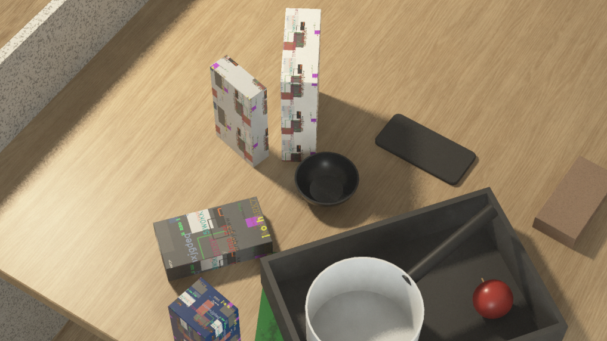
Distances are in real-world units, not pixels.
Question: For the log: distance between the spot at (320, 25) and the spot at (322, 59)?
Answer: ~0.23 meters

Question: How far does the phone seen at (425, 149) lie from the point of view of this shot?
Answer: ~1.88 meters

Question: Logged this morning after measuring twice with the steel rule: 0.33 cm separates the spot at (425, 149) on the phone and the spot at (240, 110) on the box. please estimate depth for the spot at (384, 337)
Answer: ~1.68 meters

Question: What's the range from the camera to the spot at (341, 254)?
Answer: ~1.74 meters

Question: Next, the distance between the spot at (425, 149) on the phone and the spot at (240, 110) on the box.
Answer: It looks closer to 0.33 meters, so I'd double-check that 0.33 cm.

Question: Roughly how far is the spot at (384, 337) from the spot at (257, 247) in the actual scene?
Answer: ~0.24 meters

